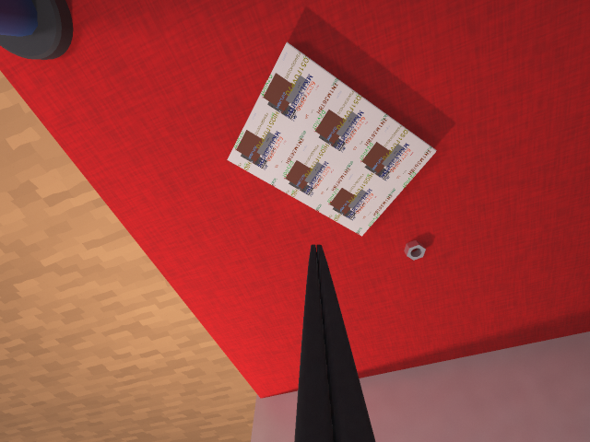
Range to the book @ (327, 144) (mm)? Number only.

340

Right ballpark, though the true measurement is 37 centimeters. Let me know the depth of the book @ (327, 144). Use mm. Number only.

370

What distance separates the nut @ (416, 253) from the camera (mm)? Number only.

477

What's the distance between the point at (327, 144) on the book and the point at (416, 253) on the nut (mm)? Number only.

253

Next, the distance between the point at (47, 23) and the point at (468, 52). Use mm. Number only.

491

